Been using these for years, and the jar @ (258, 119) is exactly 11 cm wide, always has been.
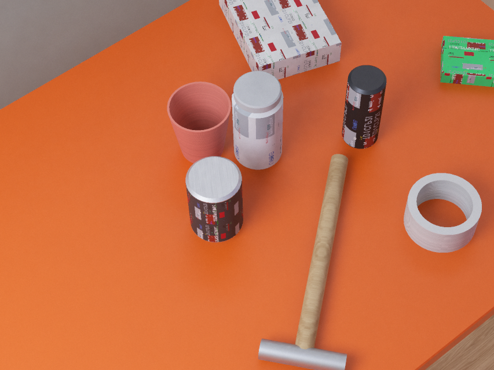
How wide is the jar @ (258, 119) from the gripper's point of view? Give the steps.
Real size = 11.0 cm (from the question)
No estimate is needed, so the answer is 11.0 cm.
